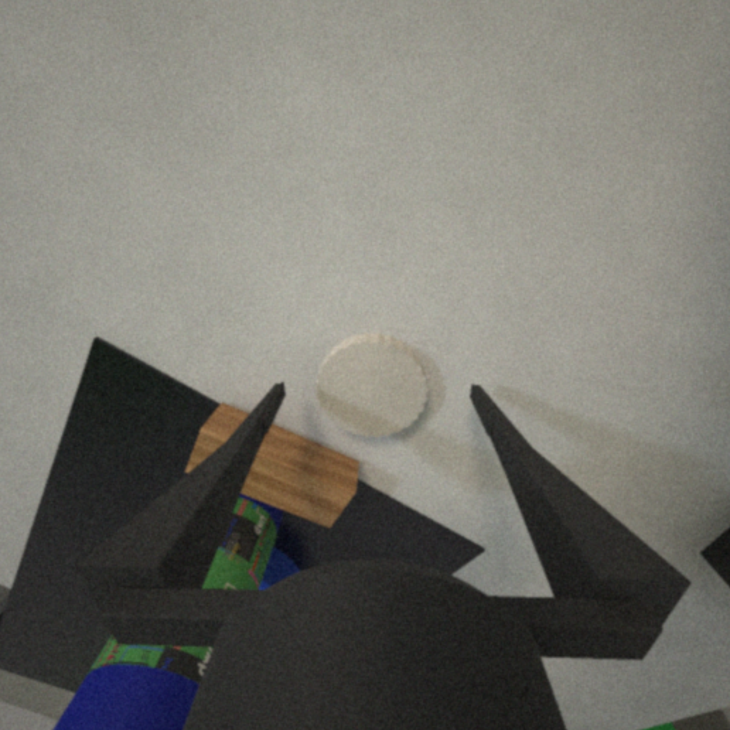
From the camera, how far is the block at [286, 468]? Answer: Roughly 0.18 m
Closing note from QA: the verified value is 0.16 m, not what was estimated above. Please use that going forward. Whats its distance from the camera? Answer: 0.16 m
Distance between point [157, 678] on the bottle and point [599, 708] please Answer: Roughly 0.4 m
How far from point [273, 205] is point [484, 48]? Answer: Roughly 0.09 m
